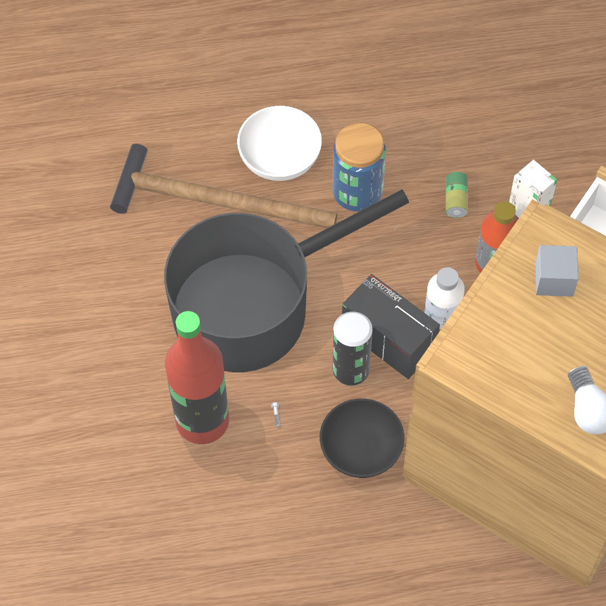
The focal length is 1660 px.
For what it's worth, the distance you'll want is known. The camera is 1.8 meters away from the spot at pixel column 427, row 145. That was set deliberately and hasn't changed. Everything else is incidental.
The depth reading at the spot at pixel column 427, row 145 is 1.8 meters.
